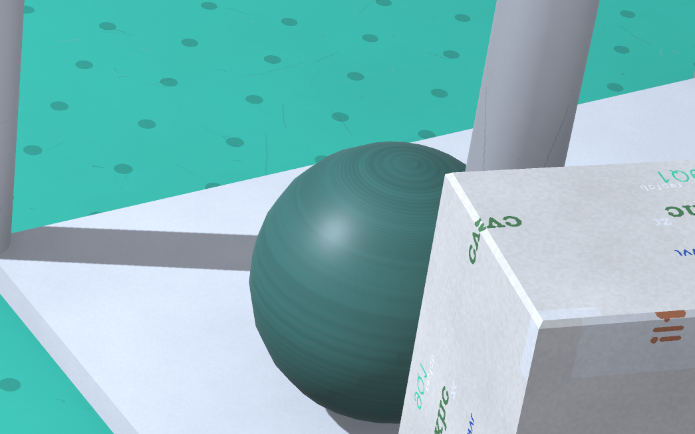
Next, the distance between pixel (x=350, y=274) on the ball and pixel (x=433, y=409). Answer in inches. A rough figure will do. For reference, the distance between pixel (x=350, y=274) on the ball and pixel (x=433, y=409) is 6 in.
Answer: 6 in
